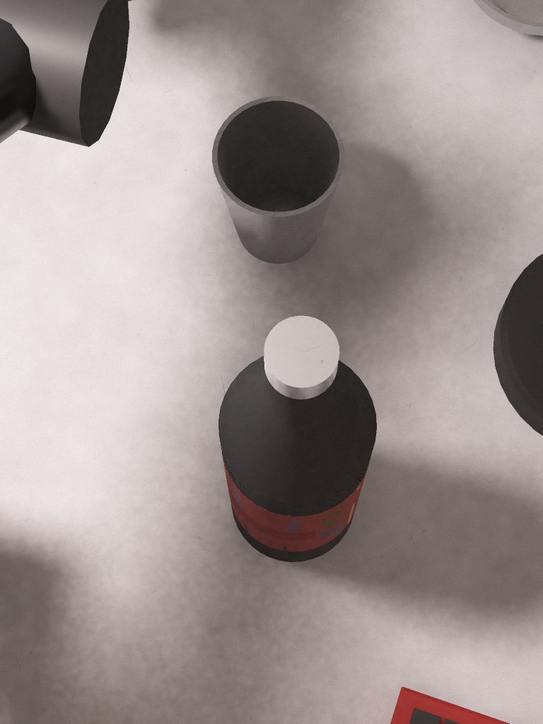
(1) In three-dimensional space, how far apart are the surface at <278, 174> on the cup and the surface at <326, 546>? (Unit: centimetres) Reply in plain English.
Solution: From the surface at <278, 174> on the cup to the surface at <326, 546> it is 24.3 cm.
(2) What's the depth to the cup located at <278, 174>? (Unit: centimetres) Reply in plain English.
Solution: The cup located at <278, 174> is at a depth of 85.2 cm.
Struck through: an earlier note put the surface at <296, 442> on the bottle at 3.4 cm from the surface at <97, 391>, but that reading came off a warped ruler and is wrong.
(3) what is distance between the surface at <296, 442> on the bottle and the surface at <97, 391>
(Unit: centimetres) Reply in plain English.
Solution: The 3D distance between the surface at <296, 442> on the bottle and the surface at <97, 391> comes to 27.4 cm.
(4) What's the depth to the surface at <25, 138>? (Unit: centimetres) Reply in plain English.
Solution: The camera is separated from the surface at <25, 138> by 88.5 cm.
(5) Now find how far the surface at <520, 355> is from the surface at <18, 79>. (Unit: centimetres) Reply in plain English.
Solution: In the real scene, the surface at <18, 79> and the surface at <520, 355> are separated by 38.1 cm, point to point.
